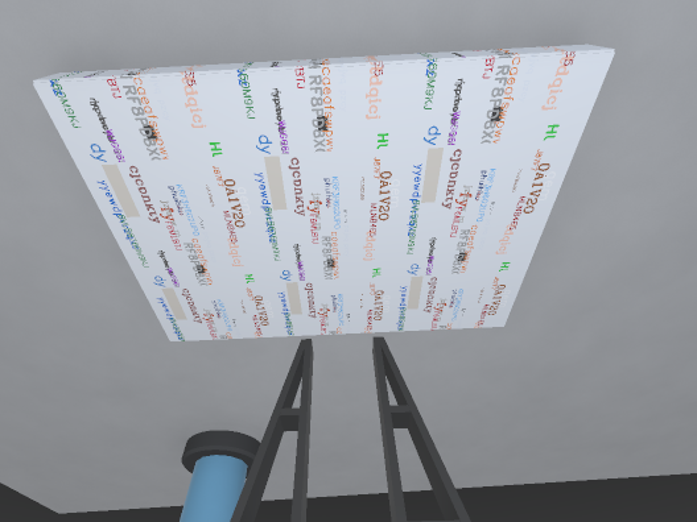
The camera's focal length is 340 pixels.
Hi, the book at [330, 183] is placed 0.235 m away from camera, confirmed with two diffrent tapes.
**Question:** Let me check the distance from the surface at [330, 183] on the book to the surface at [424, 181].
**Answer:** 0.063 m

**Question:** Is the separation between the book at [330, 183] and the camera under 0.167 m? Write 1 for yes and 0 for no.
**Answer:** 0

